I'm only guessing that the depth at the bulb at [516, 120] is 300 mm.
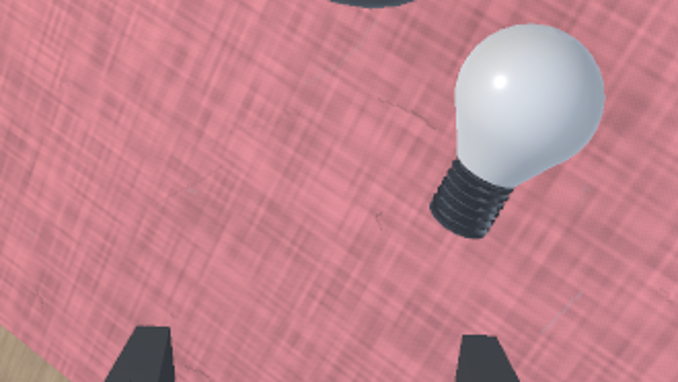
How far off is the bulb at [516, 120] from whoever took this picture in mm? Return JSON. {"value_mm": 216}
